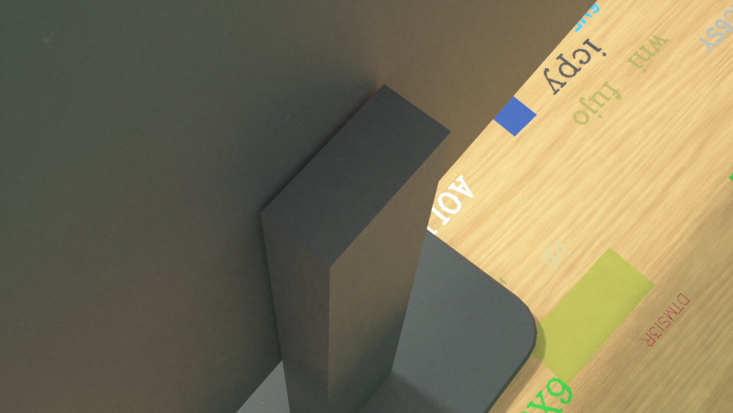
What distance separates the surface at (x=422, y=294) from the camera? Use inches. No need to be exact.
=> 21 inches.
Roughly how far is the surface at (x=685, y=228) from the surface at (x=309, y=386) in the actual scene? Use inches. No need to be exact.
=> 11 inches.
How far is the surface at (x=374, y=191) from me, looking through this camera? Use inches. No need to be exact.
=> 10 inches.
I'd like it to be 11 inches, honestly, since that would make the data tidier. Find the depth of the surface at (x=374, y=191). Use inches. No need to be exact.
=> 10 inches.
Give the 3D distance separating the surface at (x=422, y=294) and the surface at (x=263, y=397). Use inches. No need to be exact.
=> 4 inches.
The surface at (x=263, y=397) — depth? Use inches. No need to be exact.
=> 20 inches.
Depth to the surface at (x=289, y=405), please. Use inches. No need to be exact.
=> 18 inches.
